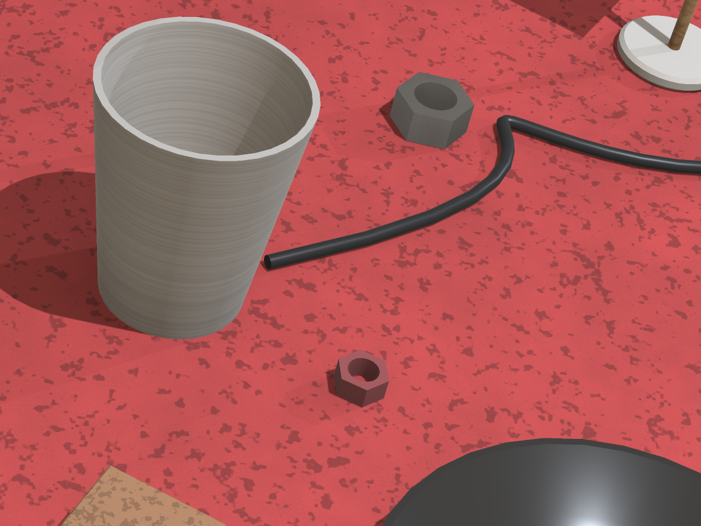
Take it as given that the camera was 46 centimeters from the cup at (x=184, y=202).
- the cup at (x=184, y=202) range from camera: 46 centimeters.
